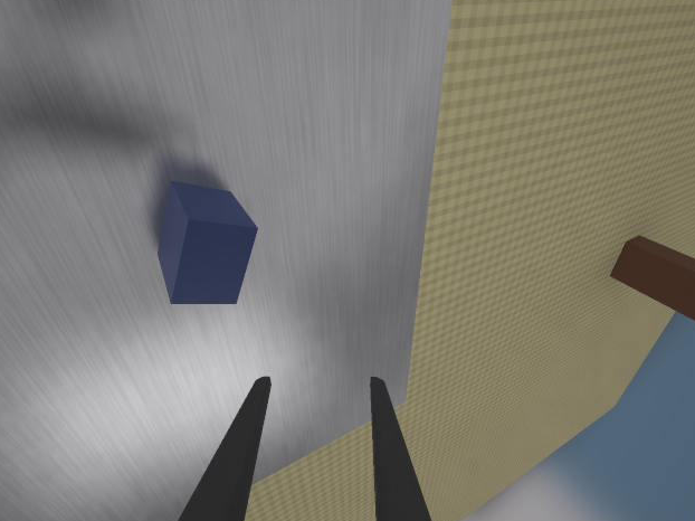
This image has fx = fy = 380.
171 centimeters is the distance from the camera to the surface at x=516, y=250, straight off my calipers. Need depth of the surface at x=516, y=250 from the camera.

171 centimeters

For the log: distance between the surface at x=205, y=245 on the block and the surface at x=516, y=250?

About 175 centimeters

